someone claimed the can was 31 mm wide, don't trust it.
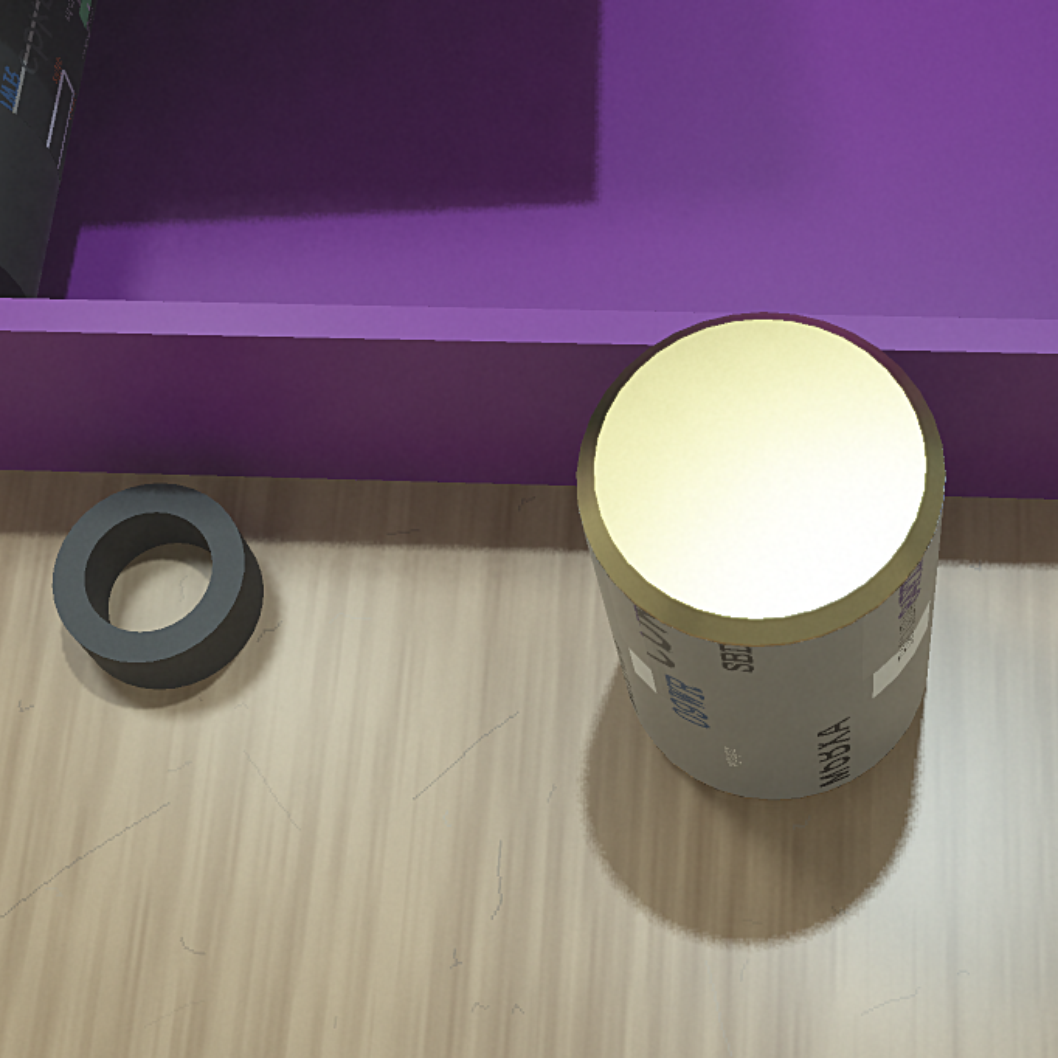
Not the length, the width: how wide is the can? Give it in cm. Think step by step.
Distance ≈ 43.6 cm
Edge pixels: (586, 539), (935, 571)
Size in pixels = sqrt((935 - 586)^2 + (571 - 539)^2) = 350 px
Focal length ≈ 2180 px
Real size = distance * size in pixels / focal length = 43.6 * 350 / 2180 = 7.0 cm
